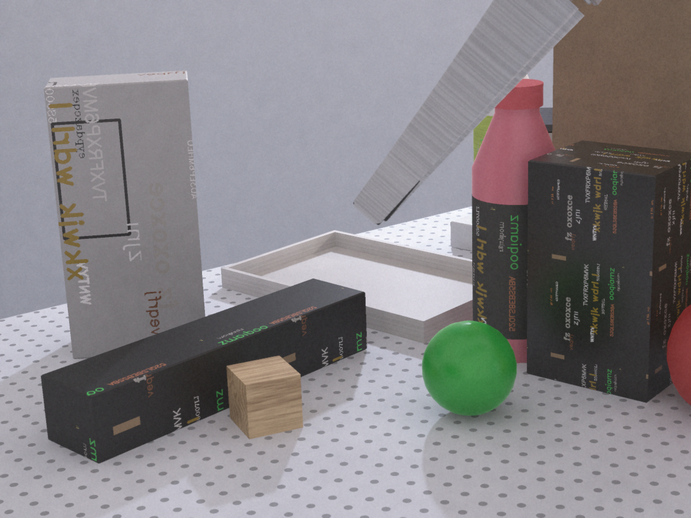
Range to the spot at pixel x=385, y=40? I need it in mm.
3095 mm
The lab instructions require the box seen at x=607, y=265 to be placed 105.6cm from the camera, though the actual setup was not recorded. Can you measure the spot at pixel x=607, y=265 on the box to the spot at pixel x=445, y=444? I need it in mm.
133 mm
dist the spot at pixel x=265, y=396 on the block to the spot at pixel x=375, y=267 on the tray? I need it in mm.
285 mm
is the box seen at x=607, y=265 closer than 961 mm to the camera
Yep
